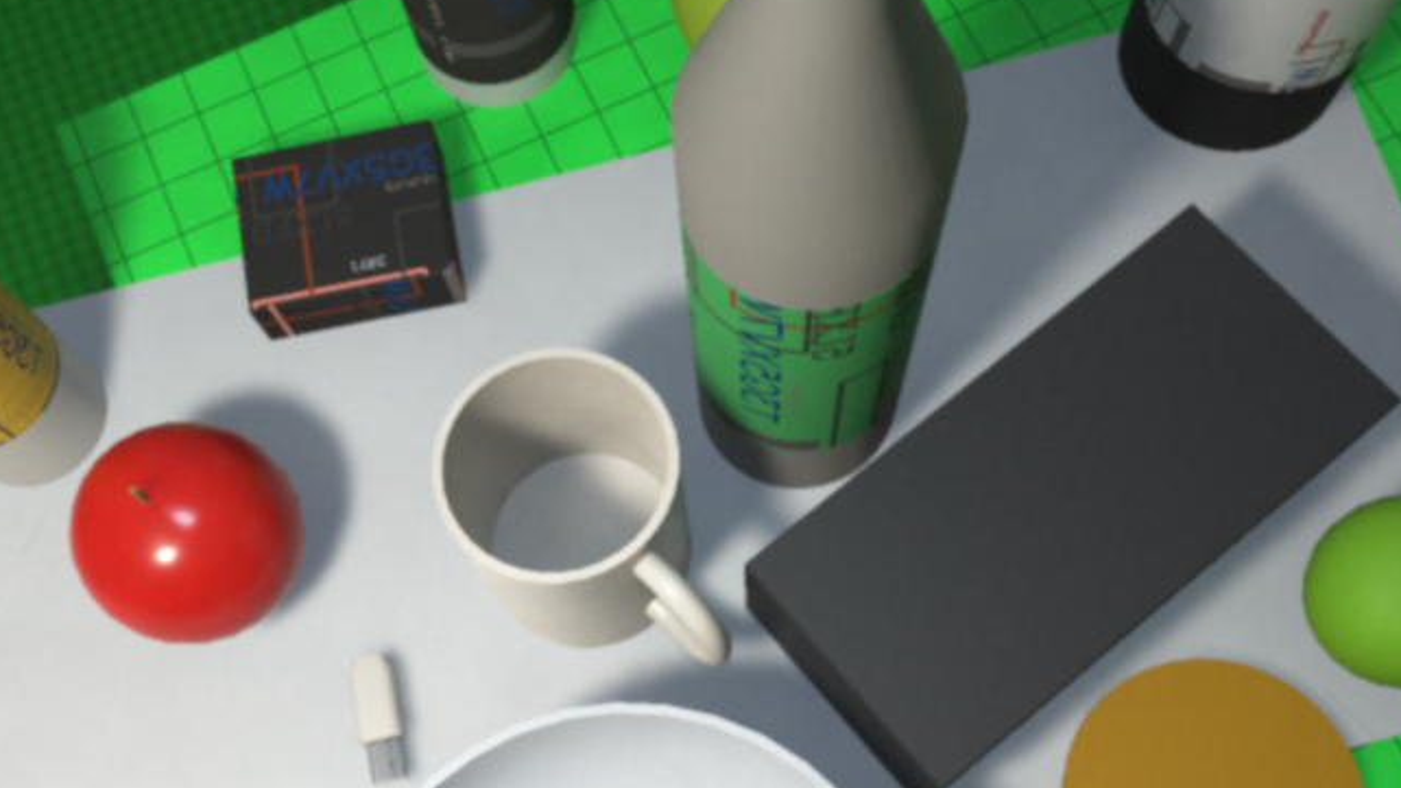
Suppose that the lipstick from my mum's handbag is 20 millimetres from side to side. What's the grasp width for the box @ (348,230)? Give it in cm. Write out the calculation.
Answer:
Distance ≈ 53.9 cm
Opposite edges: (244, 250), (451, 209)
Size in pixels = √((451 − 244)² + (250 − 209)²) = 211 px
Focal length ≈ 1400 px
Real size = distance × size in pixels ÷ focal length = 53.9 × 211 ÷ 1400 = 8.1 cm
